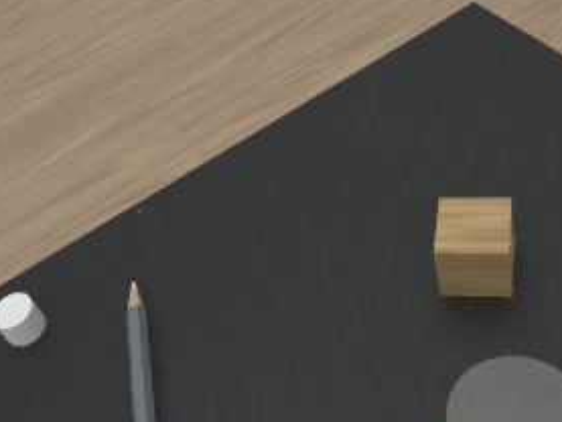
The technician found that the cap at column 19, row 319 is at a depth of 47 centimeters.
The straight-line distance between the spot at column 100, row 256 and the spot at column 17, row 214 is 175 centimeters.
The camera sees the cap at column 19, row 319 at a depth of 47 centimeters.
